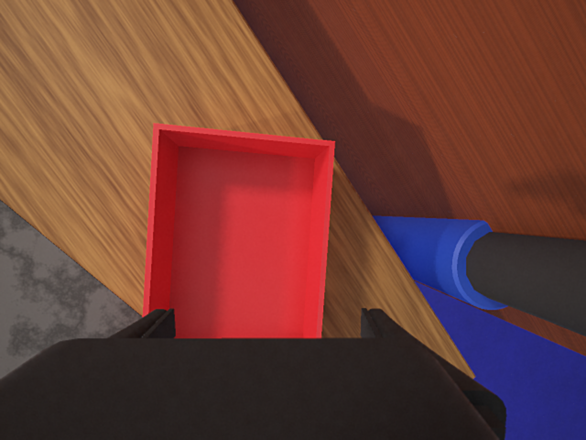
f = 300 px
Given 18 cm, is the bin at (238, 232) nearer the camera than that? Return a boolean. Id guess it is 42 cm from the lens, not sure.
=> false
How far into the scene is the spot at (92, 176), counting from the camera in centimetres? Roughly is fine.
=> 26 cm
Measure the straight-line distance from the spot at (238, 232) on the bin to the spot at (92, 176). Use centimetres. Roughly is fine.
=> 14 cm
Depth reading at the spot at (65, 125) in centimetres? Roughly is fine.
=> 26 cm
